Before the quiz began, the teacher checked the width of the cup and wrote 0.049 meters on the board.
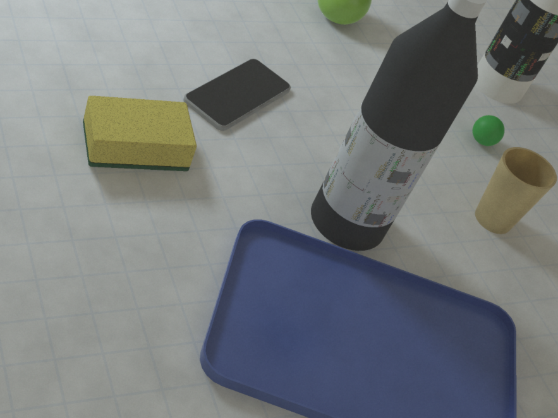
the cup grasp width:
0.049 meters
